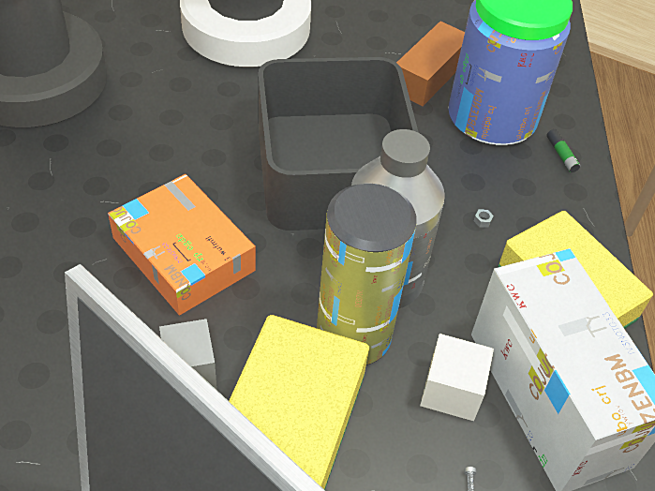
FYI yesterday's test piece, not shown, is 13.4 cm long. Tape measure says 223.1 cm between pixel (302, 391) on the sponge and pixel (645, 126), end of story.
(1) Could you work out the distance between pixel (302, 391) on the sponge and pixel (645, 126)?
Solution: 223.1 cm
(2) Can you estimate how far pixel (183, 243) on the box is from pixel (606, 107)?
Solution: 218 cm
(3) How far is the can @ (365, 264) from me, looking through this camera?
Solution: 58 cm
